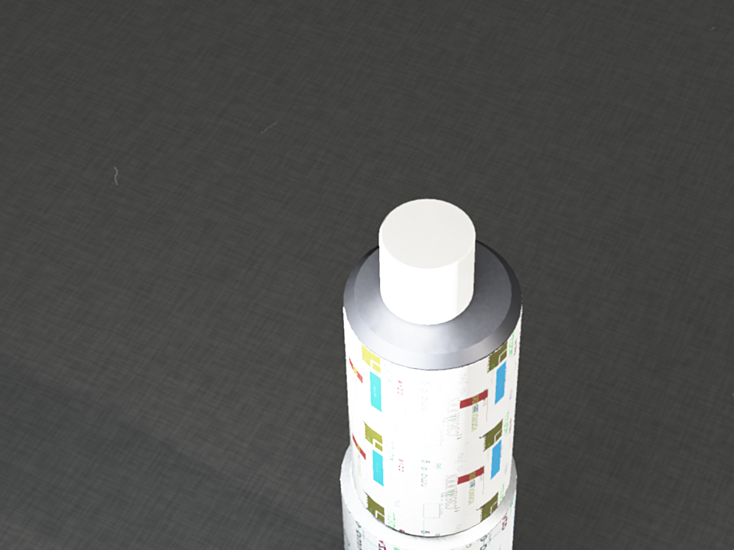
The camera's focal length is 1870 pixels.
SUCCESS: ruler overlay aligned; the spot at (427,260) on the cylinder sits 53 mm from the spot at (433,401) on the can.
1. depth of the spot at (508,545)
about 726 mm
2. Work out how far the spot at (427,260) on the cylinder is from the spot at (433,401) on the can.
53 mm
